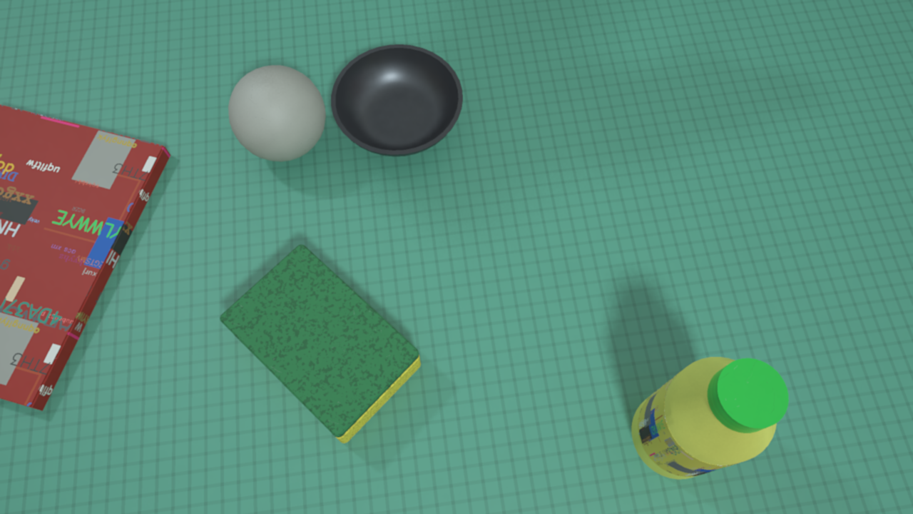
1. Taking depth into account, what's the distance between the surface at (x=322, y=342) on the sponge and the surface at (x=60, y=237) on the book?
Around 18.6 cm.
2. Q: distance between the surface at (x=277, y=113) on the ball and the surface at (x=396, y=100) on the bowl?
Around 9.5 cm.
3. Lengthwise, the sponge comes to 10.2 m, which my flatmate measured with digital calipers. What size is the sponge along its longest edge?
I think there's been a mix-up: it looks like 10.2 cm, not 10.2 m.
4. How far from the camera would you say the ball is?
Around 42.2 cm.
